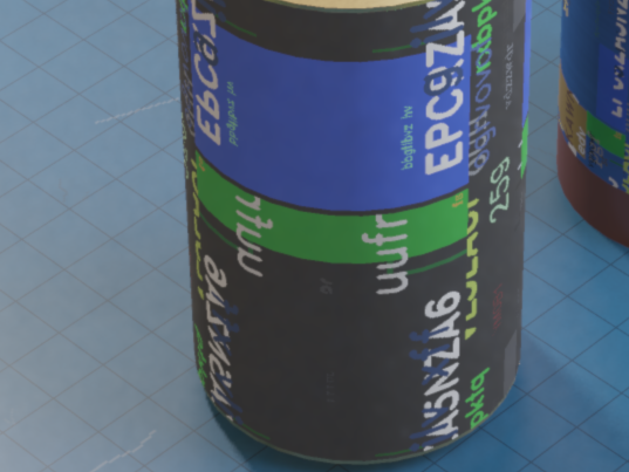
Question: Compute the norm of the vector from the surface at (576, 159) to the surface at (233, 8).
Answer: Just about 0.138 metres.

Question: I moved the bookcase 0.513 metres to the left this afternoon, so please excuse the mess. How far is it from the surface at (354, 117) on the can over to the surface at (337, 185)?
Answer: My estimate is 0.017 metres.

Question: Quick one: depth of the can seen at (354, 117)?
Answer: The depth is 0.639 metres.

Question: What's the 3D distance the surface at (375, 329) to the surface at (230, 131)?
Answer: Approximately 0.05 metres.

